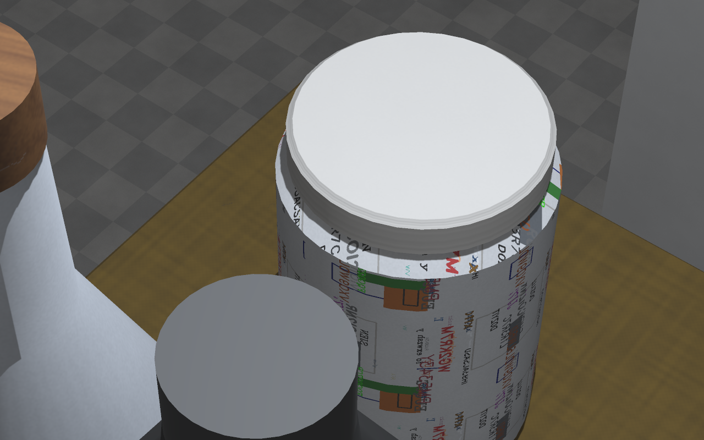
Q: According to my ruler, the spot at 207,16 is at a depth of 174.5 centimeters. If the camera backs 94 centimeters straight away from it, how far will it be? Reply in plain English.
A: It works out to 268.5 centimeters.
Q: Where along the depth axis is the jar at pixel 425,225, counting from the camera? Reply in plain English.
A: The depth of the jar at pixel 425,225 is 50.1 centimeters.
